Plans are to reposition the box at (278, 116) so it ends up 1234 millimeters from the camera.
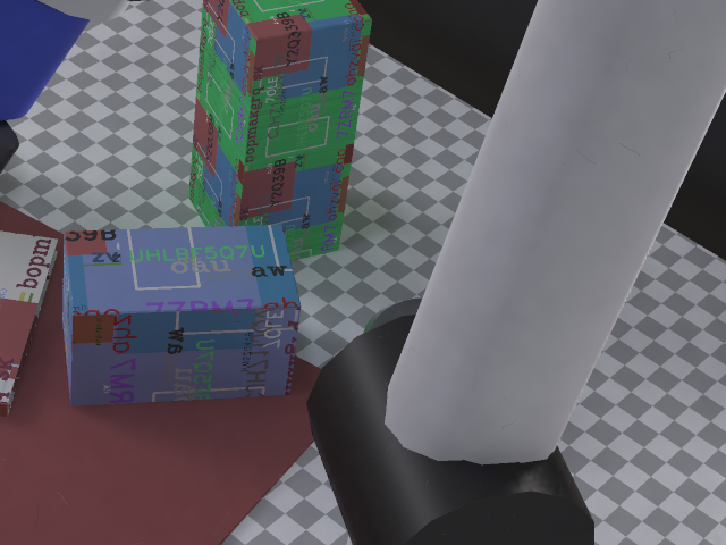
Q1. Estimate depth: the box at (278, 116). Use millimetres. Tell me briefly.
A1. The range from the camera to the box at (278, 116) is 1118 millimeters.

